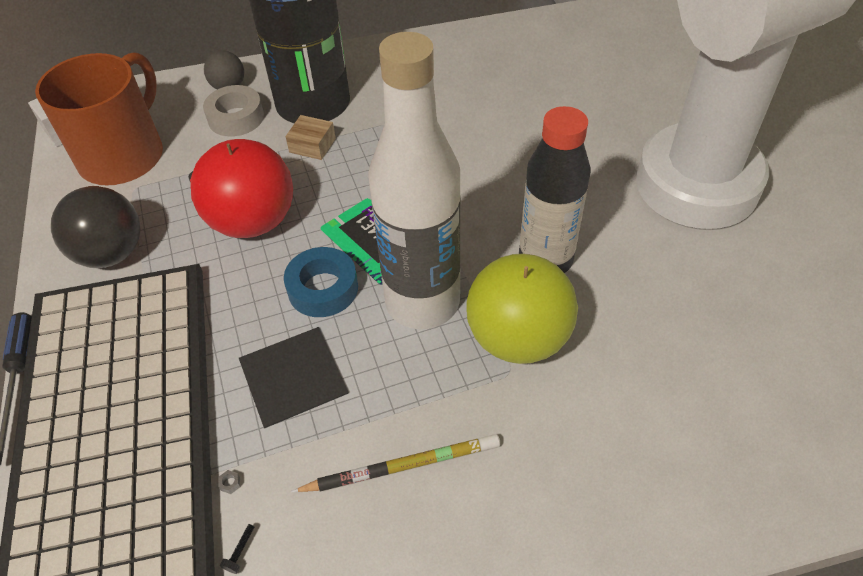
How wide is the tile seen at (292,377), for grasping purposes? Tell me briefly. Approximately 2.5 inches.
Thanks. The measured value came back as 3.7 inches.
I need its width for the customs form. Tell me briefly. 3.7 inches
